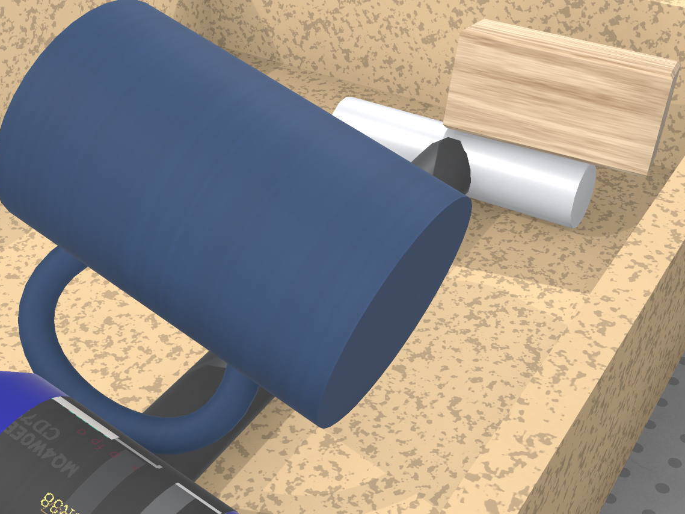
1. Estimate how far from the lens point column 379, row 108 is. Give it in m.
0.456 m
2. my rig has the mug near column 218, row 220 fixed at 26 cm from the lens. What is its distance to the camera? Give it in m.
0.26 m
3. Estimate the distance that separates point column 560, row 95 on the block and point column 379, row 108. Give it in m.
0.081 m
